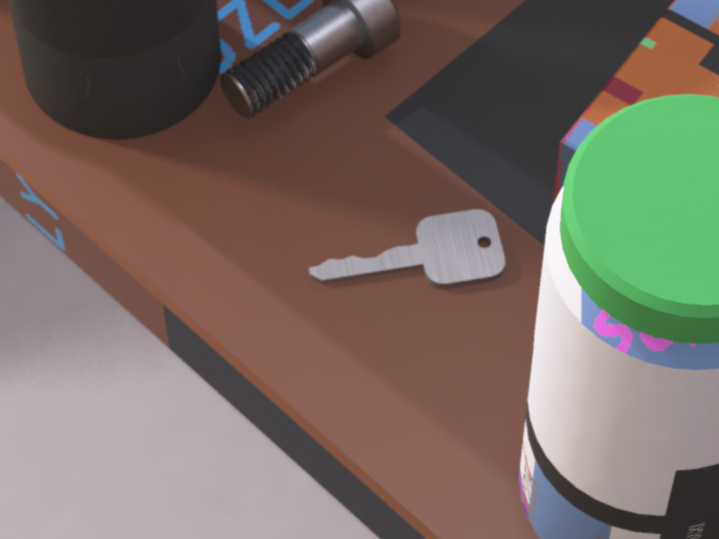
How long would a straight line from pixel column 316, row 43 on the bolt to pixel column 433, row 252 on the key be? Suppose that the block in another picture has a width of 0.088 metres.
Approx. 0.073 metres
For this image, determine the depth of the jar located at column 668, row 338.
Approx. 0.512 metres
